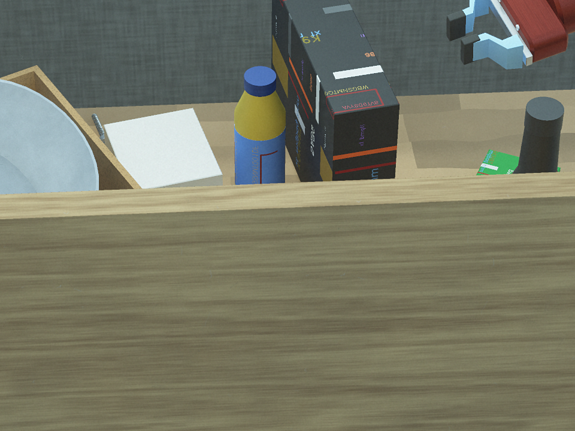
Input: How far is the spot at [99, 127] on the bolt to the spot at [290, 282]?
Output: Approx. 93.1 centimetres
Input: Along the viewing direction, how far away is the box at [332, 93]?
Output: Approx. 176.9 centimetres
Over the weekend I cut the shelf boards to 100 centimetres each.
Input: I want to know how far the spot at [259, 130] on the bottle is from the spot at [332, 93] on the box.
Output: Approx. 10.2 centimetres
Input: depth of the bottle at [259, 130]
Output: Approx. 184 centimetres
